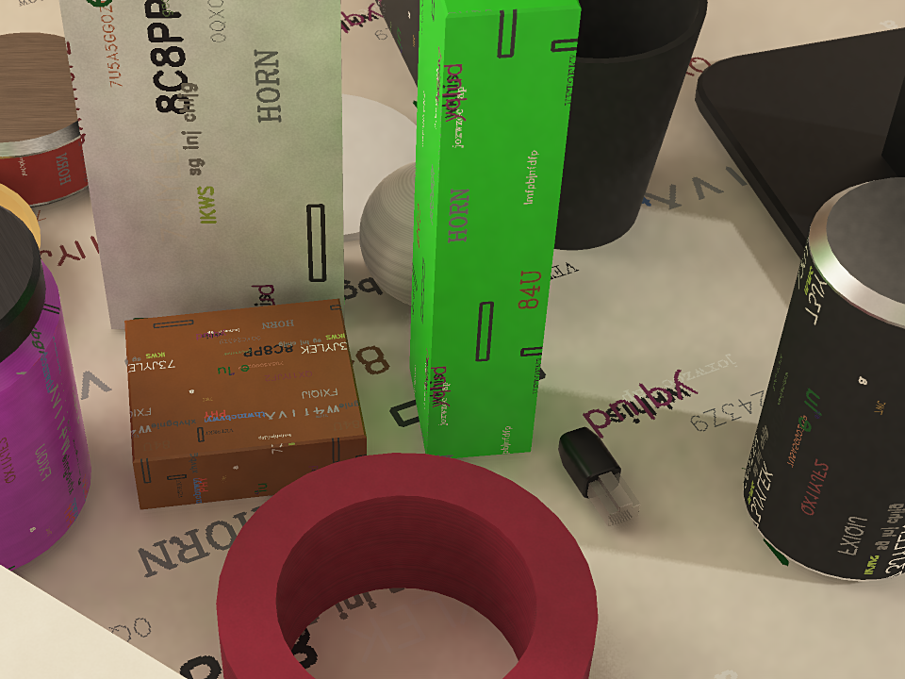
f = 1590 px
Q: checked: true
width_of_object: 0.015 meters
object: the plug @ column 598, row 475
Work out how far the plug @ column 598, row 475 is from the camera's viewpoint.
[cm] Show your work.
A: Real span = 1.5 cm, as given
Opposite edges: (578, 489), (617, 464)
Span in the image = √((617 − 578)² + (489 − 464)²) = 46 px
Distance = focal length × real span / span in the image = 1590 × 1.5 / 46 = 51.8 cm
